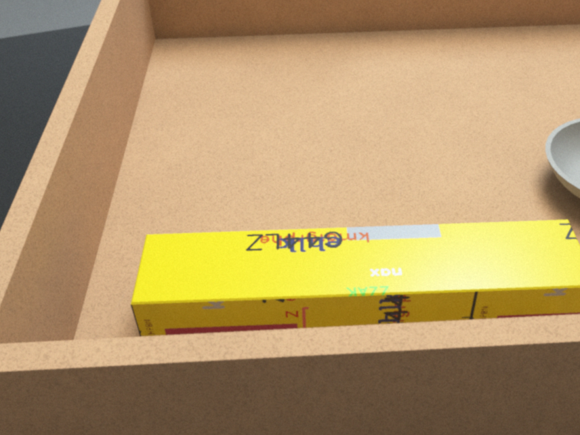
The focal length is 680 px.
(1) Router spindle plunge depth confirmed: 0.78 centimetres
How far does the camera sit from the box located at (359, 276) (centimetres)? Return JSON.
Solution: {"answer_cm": 31}
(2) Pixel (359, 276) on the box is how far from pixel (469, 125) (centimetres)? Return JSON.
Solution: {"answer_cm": 20.1}
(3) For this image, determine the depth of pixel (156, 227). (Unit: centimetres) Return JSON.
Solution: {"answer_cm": 39.8}
